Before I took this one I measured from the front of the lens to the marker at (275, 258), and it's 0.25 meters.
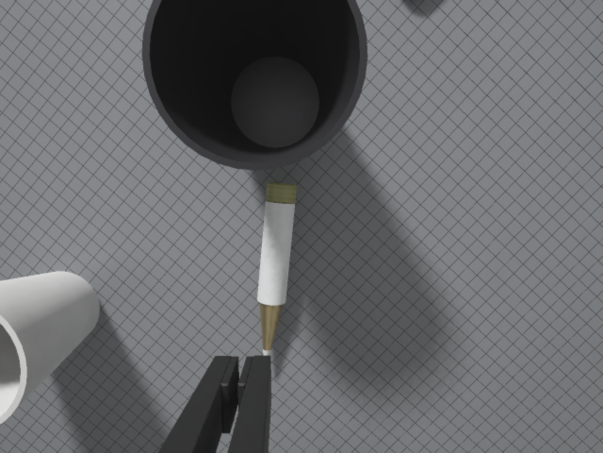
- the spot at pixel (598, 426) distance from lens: 0.28 meters
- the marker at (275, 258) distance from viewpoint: 0.25 meters
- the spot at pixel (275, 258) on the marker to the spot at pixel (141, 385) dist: 0.138 meters
